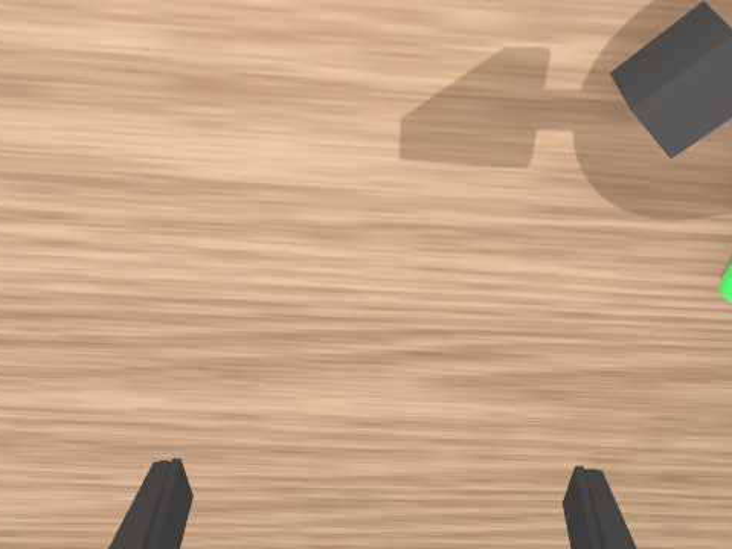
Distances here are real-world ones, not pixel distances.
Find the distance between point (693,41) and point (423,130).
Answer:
roughly 7.7cm
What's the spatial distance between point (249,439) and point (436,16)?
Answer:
roughly 20.6cm
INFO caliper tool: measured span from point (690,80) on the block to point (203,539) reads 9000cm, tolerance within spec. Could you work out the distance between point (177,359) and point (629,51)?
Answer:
roughly 19.8cm
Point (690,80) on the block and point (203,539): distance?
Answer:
That 9000cm doesn't fit this picture. I'd estimate 32.5cm.
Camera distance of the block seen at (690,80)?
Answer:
roughly 17cm
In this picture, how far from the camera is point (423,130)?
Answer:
roughly 20.7cm
